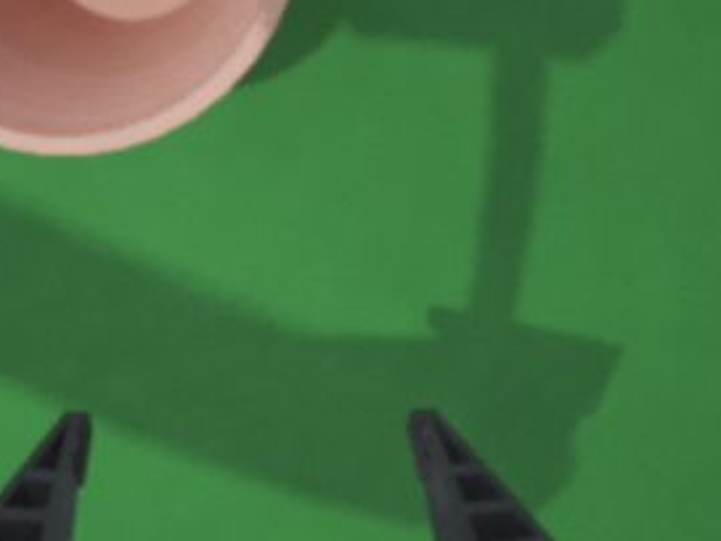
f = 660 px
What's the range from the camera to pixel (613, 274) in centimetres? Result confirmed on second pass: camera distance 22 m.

Roughly 22.2 centimetres. The 22 m figure must have the wrong number or unit.

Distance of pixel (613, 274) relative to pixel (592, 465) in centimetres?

Around 9.3 centimetres.

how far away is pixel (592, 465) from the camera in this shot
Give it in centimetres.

Around 26.8 centimetres.

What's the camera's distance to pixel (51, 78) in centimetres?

Around 11.8 centimetres.

